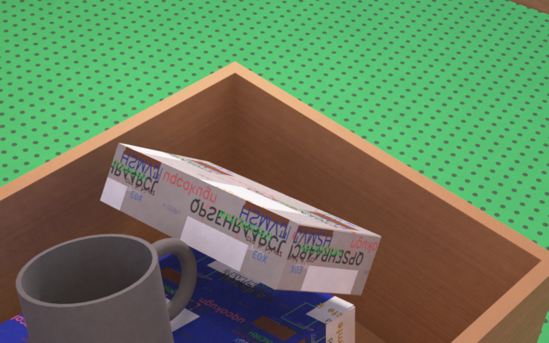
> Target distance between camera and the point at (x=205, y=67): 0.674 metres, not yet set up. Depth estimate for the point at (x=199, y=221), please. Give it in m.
0.653
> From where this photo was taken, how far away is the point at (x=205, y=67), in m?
1.114
